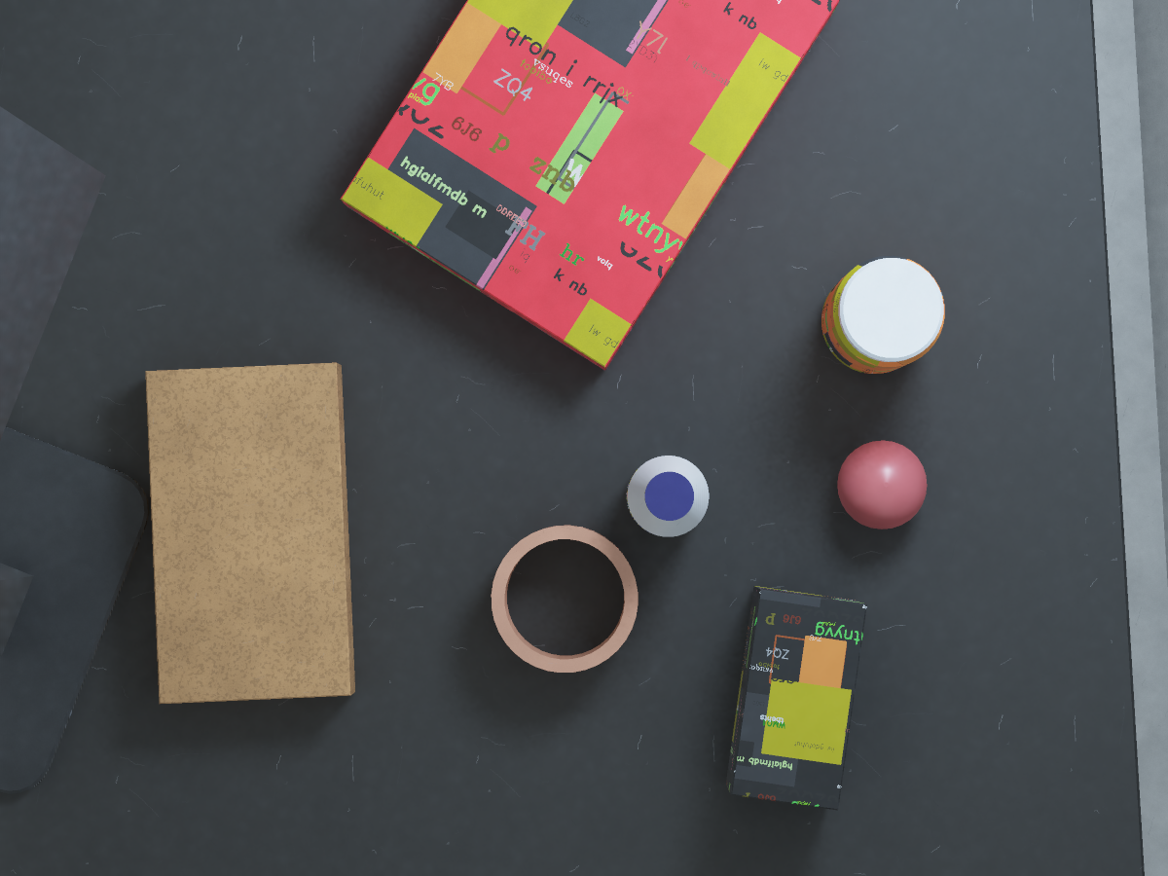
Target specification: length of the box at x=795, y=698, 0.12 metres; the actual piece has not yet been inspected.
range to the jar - 1.89 metres
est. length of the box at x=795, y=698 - 0.13 metres
